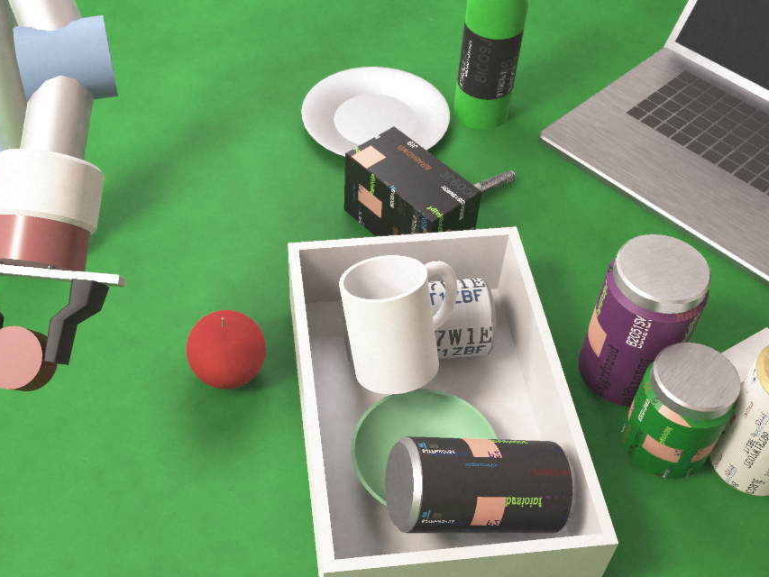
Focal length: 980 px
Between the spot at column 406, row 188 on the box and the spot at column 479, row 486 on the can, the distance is 316mm.
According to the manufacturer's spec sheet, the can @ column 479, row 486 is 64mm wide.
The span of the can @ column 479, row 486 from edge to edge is 64mm.
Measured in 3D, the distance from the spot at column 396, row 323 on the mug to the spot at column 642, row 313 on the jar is 187mm.
